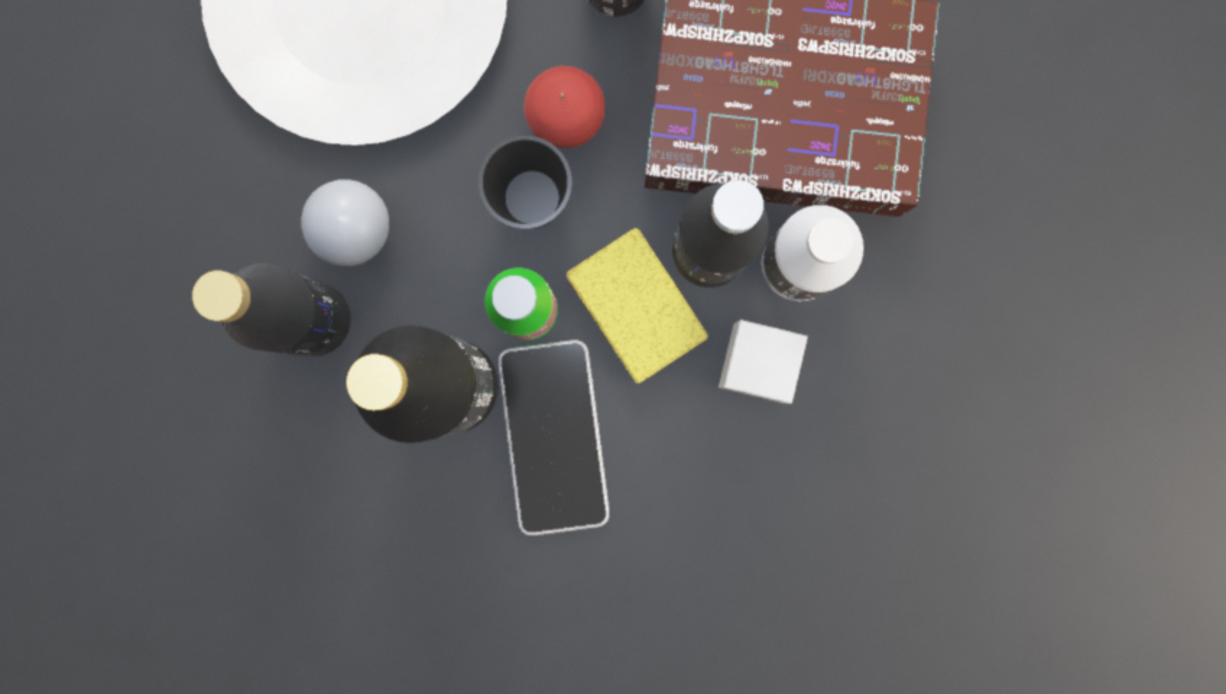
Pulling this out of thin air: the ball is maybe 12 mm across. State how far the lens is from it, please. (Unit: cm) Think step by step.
True size ≈ 6.3 cm
Edges: (302, 222), (388, 222)
Apparent size = 388 - 302 = 86 px
Focal length ≈ 1200 px
Distance = focal length · true size / apparent size = 1200 · 6.3 / 86 = 87.9 cm
